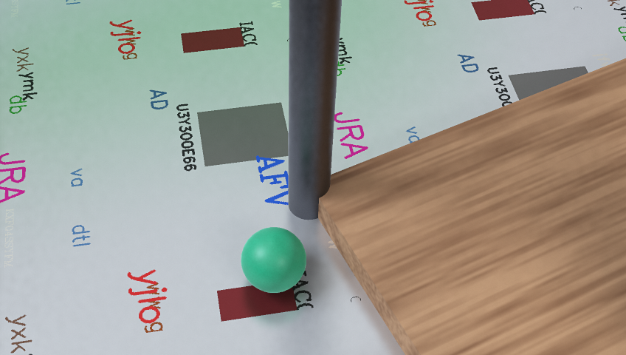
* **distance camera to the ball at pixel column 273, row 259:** 39.6 cm
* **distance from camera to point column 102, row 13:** 53.2 cm
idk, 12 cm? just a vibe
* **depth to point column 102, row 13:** 53.2 cm
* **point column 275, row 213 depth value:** 44.5 cm
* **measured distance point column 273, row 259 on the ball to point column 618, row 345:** 15.2 cm
